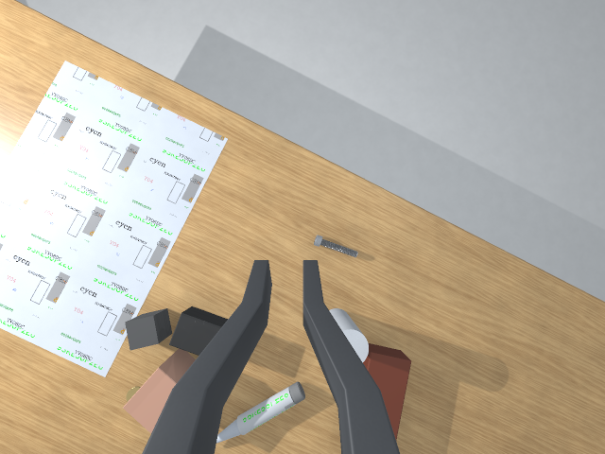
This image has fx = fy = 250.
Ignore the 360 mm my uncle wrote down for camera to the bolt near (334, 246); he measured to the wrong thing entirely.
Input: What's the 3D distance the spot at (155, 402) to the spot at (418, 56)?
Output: 1664 mm
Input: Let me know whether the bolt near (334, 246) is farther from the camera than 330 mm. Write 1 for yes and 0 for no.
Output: 0
